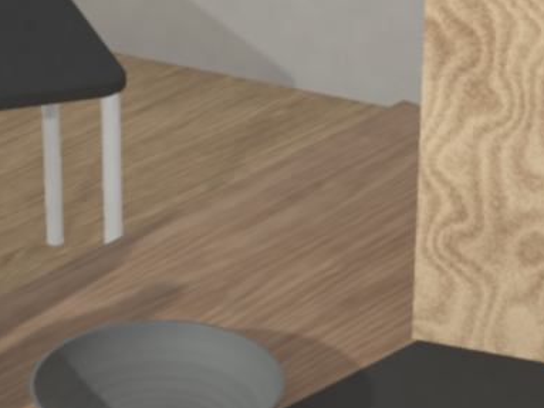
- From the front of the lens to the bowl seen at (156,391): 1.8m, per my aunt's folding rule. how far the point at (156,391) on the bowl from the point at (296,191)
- Straight line: 0.38m.
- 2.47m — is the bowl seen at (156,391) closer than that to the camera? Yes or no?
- Yes
